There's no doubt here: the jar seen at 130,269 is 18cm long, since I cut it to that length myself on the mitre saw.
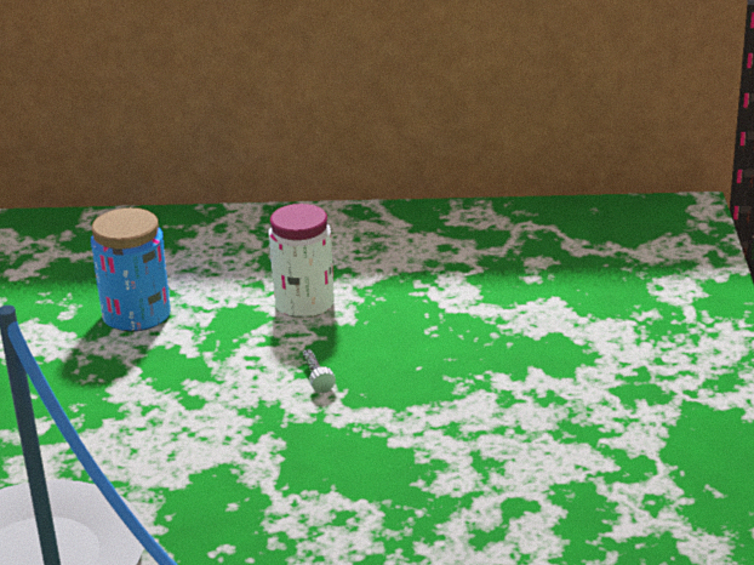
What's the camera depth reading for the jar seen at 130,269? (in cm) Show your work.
Physical size: about 18.0 cm, as given
Edges: (122, 208), (138, 330)
Size in pixels = sqrt((138 - 122)^2 + (330 - 208)^2) = 123 px
Focal length: about 1690 px
Distance from the camera = focal length * physical size / size in pixels = 1690 * 18.0 / 123 = 247.3 cm
